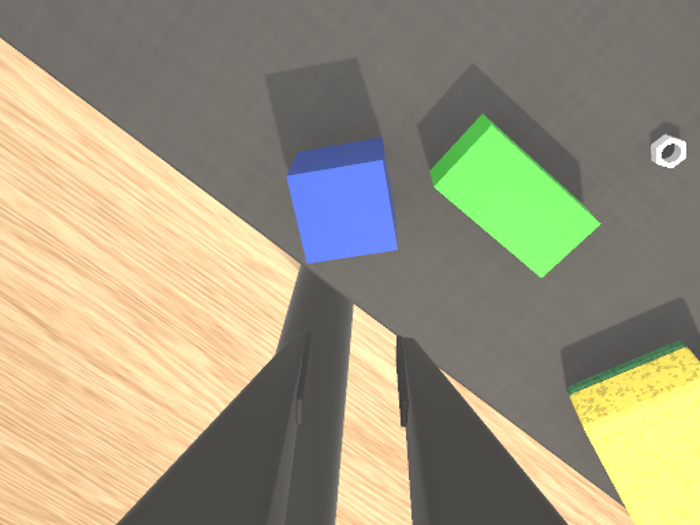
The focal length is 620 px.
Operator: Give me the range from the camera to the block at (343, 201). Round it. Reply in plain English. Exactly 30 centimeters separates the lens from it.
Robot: You said it's 30 centimeters.
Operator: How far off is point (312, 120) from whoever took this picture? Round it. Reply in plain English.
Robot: The camera is 33 centimeters from point (312, 120).
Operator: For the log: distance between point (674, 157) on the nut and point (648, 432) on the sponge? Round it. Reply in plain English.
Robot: I get 16 centimeters.
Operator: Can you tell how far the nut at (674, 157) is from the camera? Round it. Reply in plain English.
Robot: The depth is 33 centimeters.
